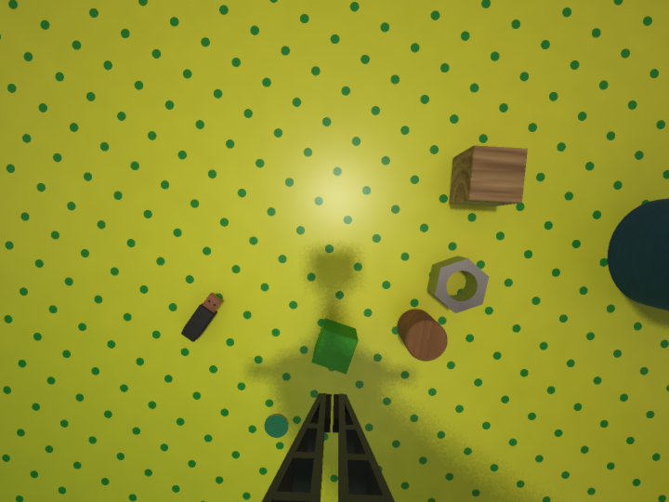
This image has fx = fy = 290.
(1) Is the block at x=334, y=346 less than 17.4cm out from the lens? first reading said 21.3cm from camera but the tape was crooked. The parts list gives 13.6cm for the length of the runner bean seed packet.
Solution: No
